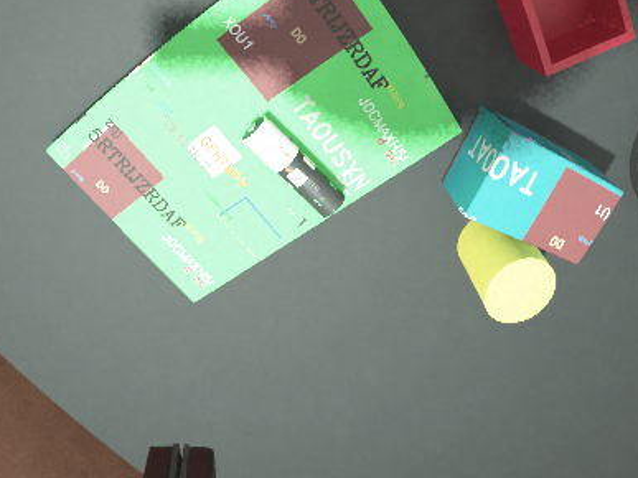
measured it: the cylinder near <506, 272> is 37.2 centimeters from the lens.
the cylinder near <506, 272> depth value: 37.2 centimeters
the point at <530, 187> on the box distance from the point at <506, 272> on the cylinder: 6.3 centimeters
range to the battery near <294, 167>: 35.7 centimeters
